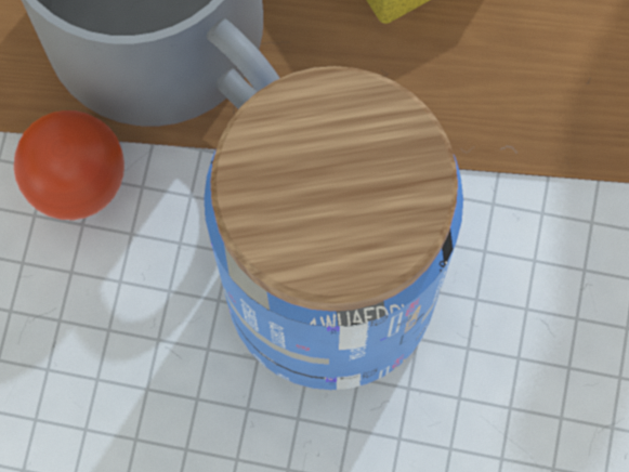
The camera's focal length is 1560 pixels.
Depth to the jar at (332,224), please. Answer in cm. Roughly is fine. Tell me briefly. Around 47 cm.
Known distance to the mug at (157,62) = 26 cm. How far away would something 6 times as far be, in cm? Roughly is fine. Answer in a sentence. That comes to 156 cm.
